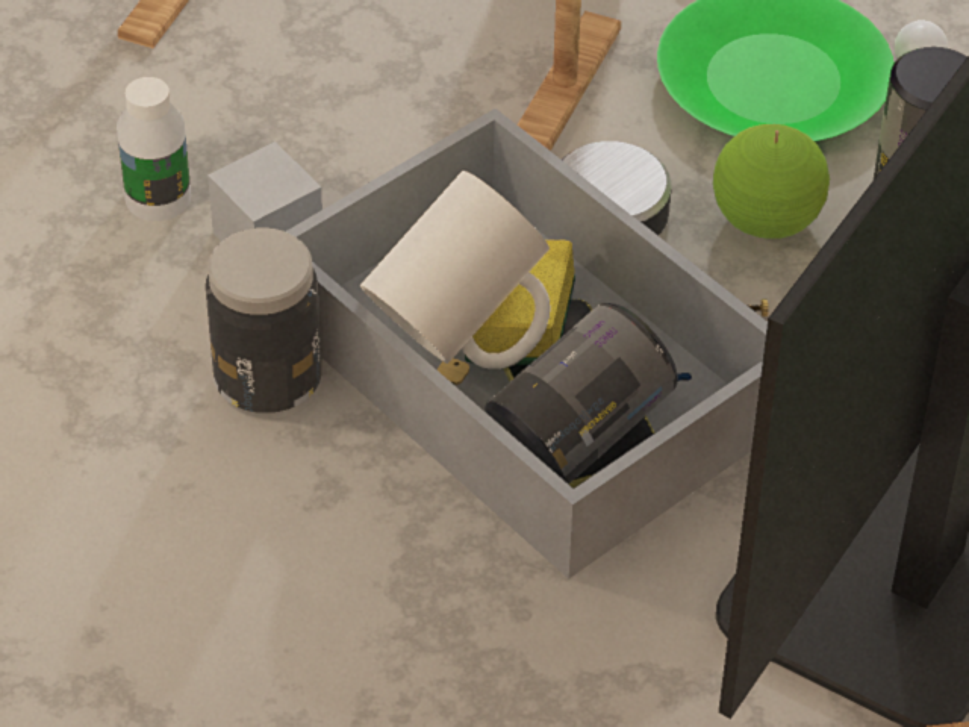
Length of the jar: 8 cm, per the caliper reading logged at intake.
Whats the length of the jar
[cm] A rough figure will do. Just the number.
8
